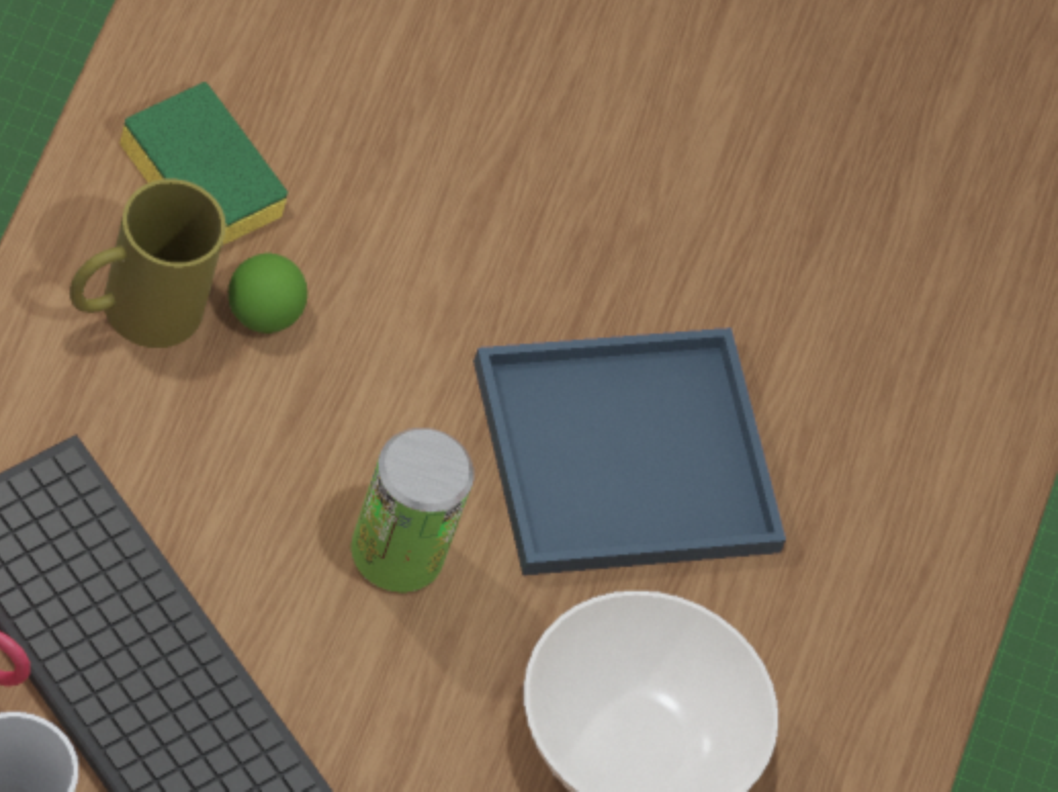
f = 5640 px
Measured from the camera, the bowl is 3.89 meters away.
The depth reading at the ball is 3.96 meters.
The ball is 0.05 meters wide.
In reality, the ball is 0.05 meters wide.
